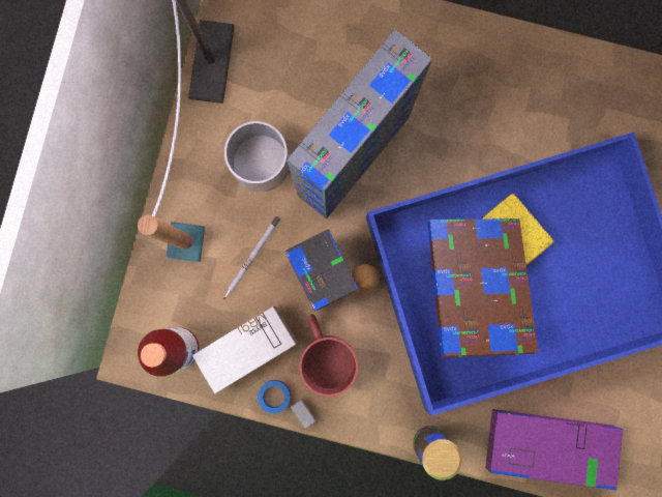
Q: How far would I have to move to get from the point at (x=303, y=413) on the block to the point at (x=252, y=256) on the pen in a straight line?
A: around 24.5 cm
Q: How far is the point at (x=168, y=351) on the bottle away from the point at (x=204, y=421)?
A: around 104.5 cm
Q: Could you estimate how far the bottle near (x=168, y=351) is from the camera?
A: around 105.6 cm
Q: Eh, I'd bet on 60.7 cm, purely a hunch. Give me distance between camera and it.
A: around 105.6 cm
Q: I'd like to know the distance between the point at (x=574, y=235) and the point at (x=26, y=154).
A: around 78.1 cm
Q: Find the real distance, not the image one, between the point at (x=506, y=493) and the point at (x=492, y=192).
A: around 109.7 cm
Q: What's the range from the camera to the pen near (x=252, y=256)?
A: around 120.6 cm
